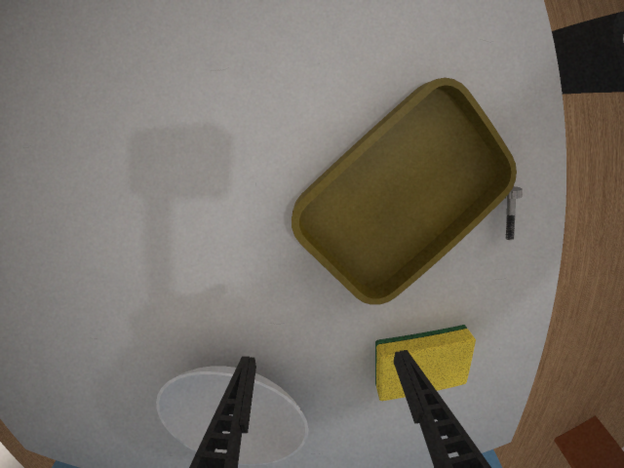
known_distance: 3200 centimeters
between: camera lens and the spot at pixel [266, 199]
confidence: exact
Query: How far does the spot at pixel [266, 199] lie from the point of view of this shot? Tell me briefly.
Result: About 23.3 centimeters, going by the photo. Is 3200 centimeters a typo?
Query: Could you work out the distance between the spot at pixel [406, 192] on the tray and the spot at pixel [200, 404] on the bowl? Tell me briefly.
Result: Roughly 29 centimeters in a straight line.
